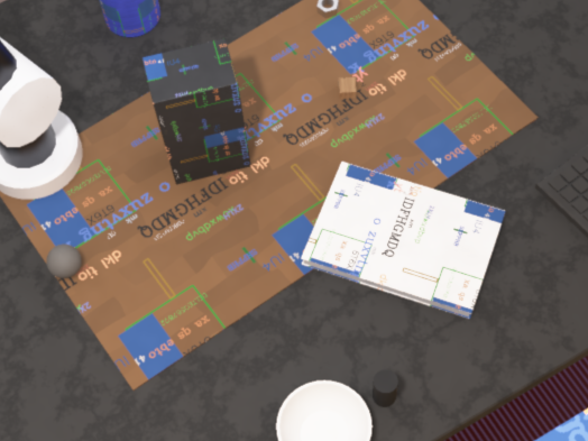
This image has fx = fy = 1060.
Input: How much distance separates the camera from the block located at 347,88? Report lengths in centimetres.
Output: 133.7
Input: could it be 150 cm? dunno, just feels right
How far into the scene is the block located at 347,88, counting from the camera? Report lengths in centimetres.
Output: 133.7
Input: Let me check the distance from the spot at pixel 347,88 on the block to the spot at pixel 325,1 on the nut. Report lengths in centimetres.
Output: 14.7
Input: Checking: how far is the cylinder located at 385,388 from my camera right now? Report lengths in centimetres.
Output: 111.7
